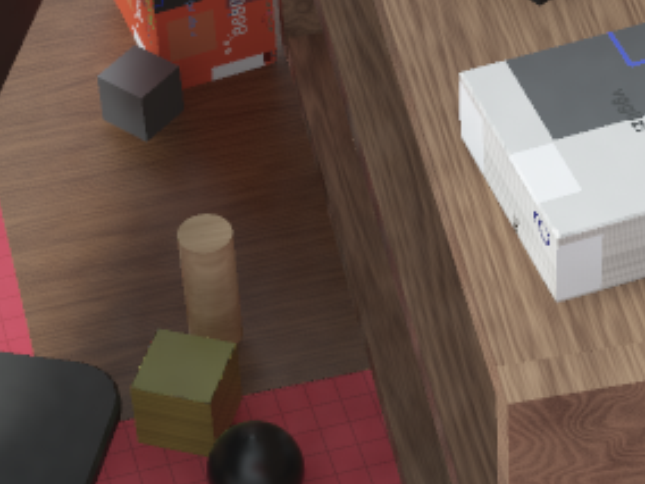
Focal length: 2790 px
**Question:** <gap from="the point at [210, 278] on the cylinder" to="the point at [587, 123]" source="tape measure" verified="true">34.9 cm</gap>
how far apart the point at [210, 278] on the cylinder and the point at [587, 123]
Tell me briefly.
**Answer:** Based on your figure, 34.9 cm.

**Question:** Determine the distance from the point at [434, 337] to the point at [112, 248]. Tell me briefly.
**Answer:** Straight line: 28.6 cm.

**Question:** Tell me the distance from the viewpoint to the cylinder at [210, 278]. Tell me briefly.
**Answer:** That's 120.1 cm.

